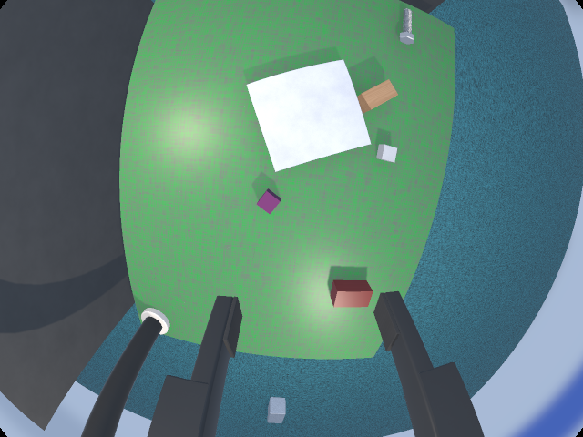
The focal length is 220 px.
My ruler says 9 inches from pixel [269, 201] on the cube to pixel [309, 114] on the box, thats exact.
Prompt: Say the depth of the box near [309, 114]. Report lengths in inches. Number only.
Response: 18.7

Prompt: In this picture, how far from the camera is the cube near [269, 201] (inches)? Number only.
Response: 21

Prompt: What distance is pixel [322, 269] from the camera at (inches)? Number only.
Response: 25.2

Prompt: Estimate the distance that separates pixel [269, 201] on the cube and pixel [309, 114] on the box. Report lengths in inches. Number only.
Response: 9

